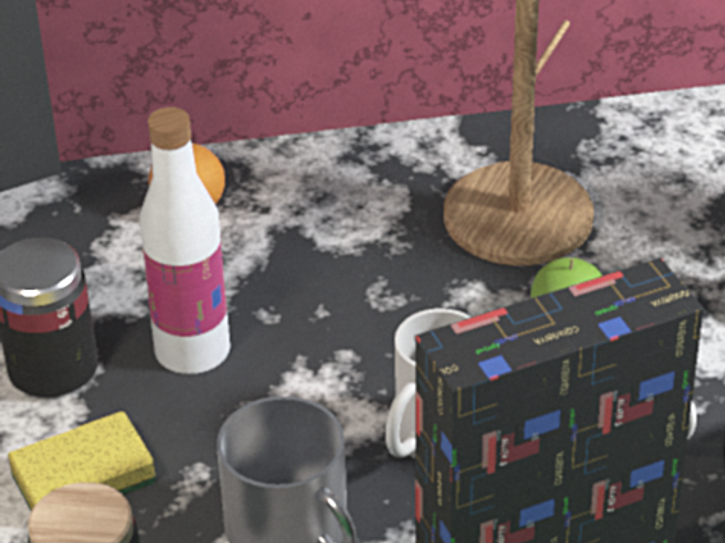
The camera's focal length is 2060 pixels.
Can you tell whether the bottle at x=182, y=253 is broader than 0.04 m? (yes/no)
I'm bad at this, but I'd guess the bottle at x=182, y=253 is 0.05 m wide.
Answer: Yes.
